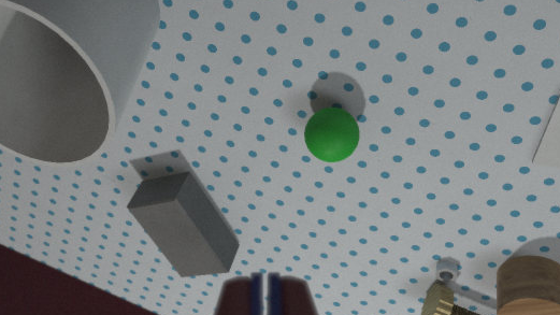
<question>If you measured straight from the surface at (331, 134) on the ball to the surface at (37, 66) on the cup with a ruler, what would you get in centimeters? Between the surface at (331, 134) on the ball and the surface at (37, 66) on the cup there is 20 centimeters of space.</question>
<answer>20</answer>
